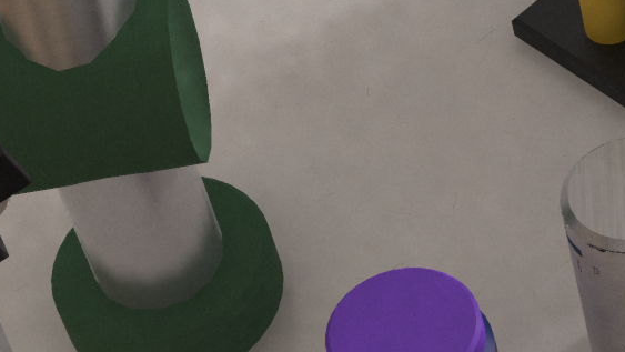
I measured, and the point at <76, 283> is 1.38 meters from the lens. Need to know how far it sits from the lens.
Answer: 1.38 meters
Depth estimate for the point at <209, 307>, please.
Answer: about 1.35 meters
